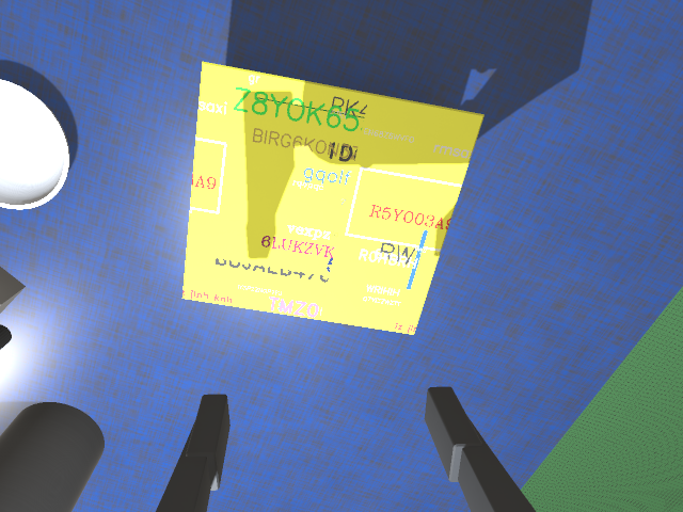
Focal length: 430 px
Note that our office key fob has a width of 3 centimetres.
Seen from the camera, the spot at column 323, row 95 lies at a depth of 19.2 centimetres.
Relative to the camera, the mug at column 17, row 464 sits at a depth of 29 centimetres.
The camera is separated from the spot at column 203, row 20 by 25.5 centimetres.
